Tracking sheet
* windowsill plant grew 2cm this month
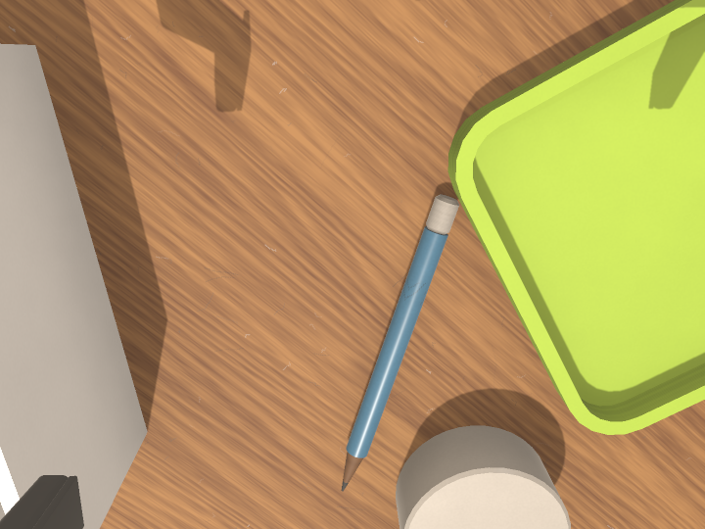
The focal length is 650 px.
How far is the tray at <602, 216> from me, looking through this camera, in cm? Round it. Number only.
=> 19
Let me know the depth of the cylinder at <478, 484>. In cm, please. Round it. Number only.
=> 20
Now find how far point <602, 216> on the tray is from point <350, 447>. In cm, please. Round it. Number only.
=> 11
